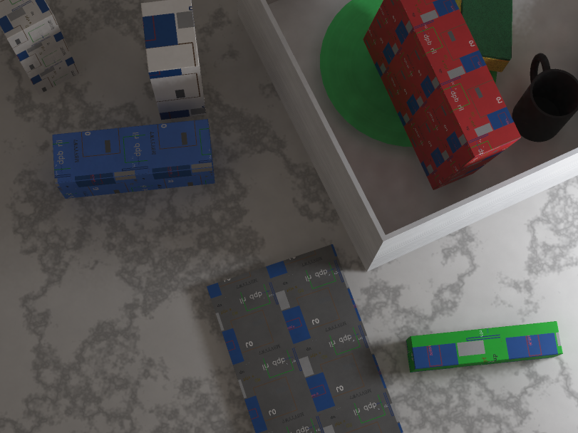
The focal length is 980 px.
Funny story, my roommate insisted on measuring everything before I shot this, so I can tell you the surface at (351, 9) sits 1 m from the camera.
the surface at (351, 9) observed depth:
1 m.
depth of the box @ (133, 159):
0.9 m.
